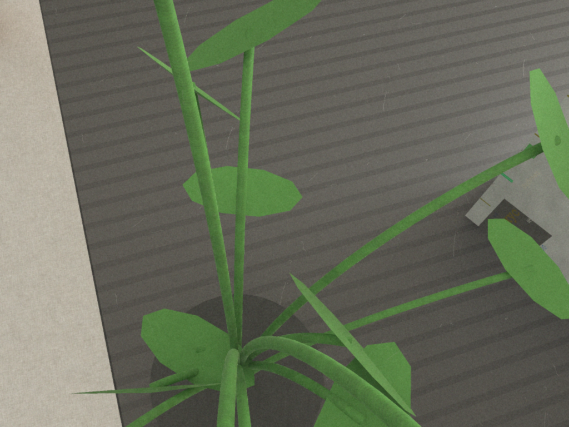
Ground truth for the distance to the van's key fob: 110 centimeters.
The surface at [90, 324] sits 114.1 centimeters from the camera.
